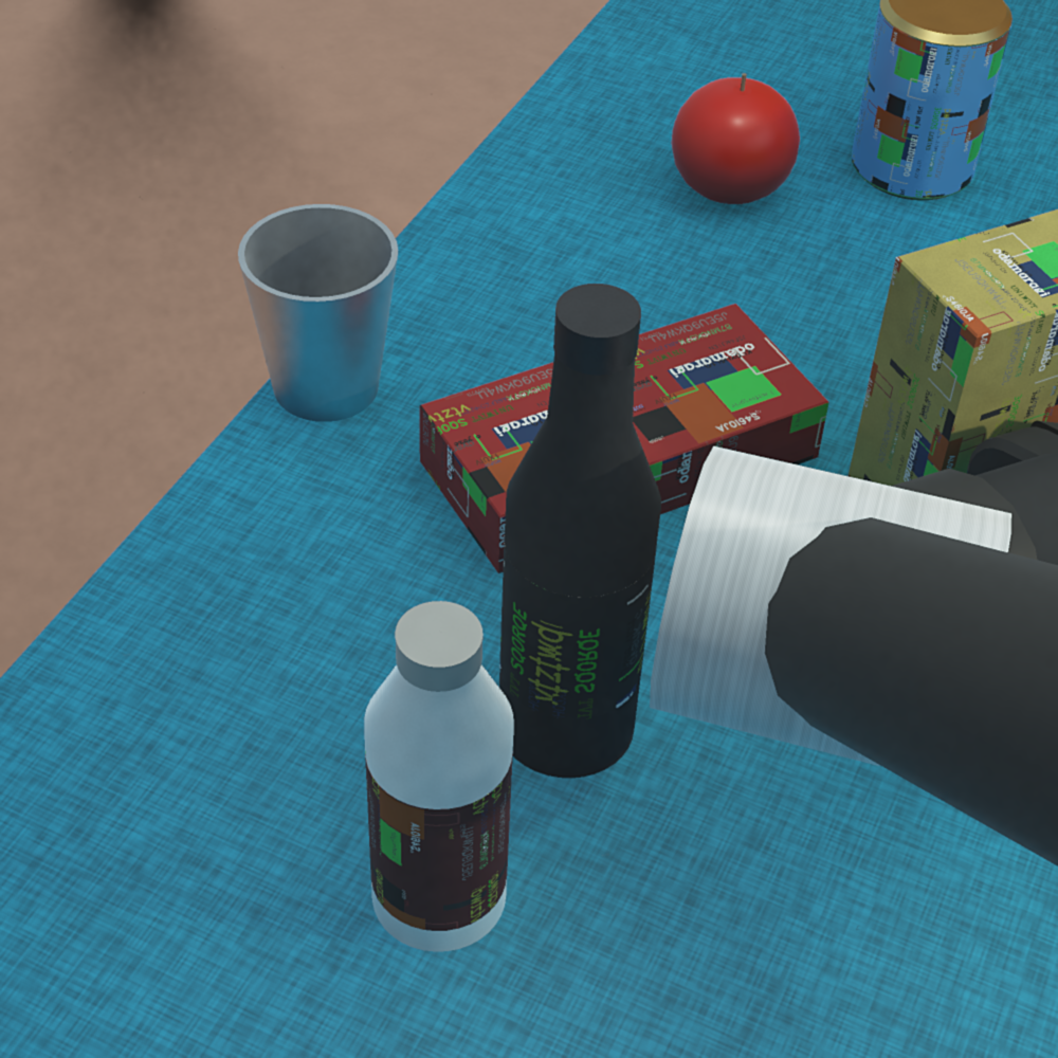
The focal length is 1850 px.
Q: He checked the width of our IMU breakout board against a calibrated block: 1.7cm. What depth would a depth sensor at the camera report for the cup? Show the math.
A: Actual size: about 6.8 cm
Edge pixels: (258, 329), (391, 293)
Size in pixels = sqrt((391 - 258)^2 + (329 - 293)^2) = 138 px
Depth = focal length * actual size / size in pixels = 1850 * 6.8 / 138 = 91.2 cm
